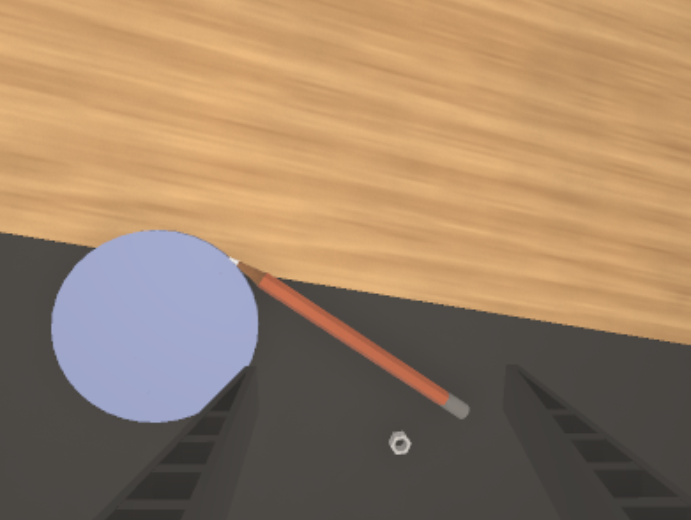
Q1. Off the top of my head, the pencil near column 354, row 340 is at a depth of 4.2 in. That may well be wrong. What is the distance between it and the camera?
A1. 8.8 in

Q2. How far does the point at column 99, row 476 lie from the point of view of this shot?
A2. 8.7 in

